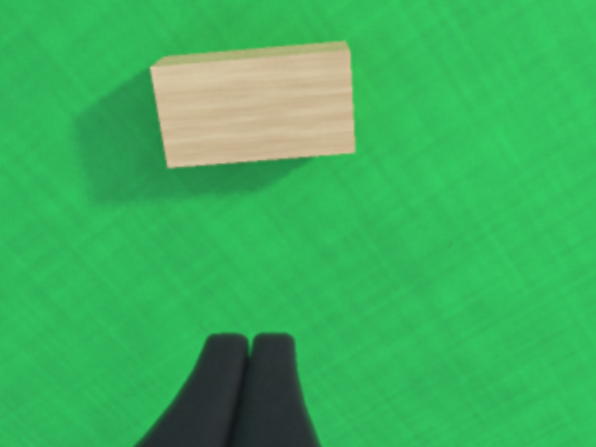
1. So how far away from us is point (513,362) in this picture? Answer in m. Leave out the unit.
0.194
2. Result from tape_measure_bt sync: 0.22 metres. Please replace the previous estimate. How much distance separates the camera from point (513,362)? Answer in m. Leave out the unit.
0.22
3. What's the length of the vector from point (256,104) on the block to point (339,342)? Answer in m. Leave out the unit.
0.089
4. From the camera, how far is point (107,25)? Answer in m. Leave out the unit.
0.179
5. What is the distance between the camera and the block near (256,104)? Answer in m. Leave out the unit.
0.168
